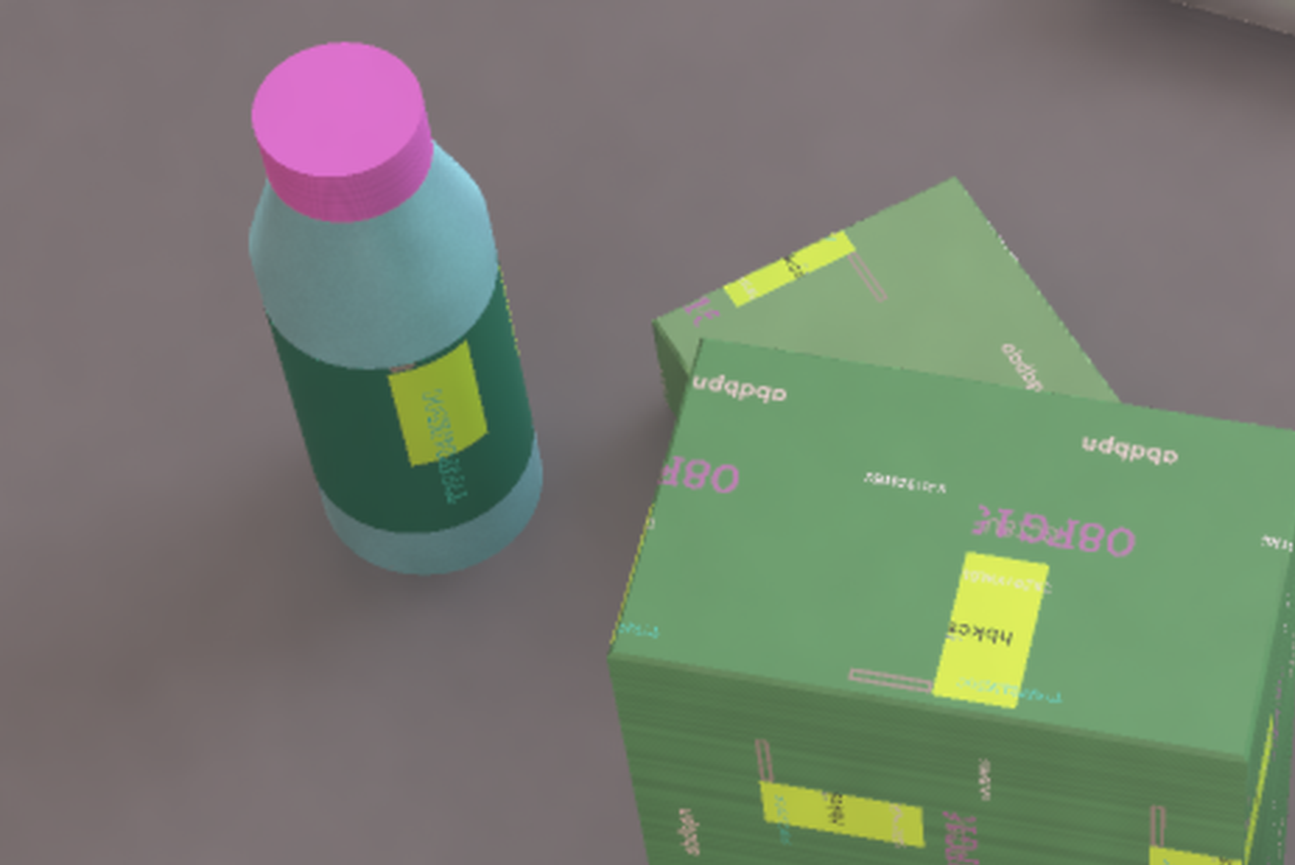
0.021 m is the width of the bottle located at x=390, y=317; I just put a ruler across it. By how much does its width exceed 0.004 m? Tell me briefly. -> It works out to 0.017 m.
